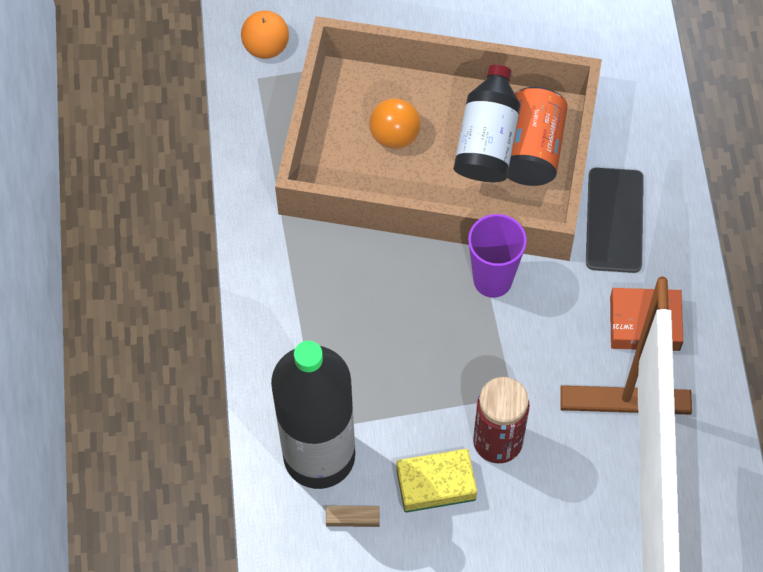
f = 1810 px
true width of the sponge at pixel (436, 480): 0.06 m
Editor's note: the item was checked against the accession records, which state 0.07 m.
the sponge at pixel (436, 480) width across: 0.07 m
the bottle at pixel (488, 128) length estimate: 0.17 m
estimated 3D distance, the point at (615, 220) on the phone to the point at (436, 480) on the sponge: 0.49 m
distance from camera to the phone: 2.64 m
